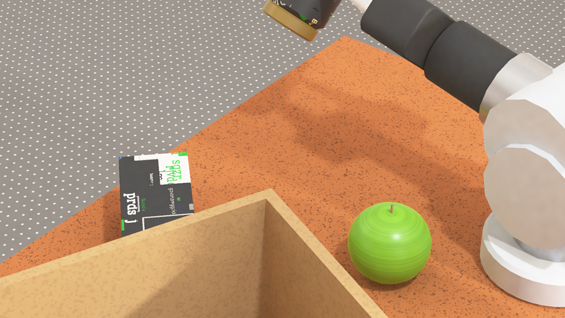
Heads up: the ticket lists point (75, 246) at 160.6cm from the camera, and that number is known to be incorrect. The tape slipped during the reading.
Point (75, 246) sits 120.3cm from the camera.
